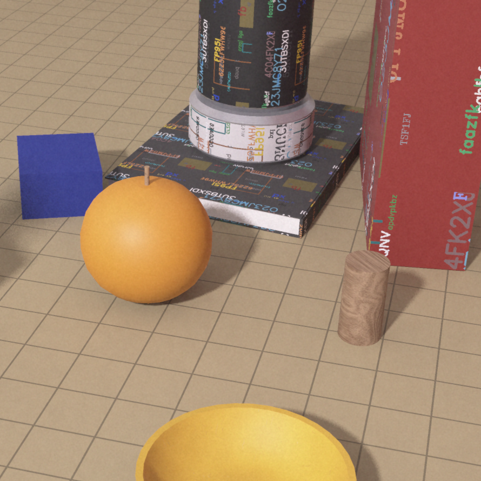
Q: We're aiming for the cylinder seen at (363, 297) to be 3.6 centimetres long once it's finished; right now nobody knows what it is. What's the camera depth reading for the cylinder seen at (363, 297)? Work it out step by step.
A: Actual size ≈ 4.9 cm
Opposite edges: (358, 345), (369, 250)
Size in the image = √((369 - 358)² + (345 - 250)²) = 96 px
Focal length ≈ 1050 px
Distance = focal length · actual size / size in the image = 1050 · 4.9 / 96 = 53.6 cm
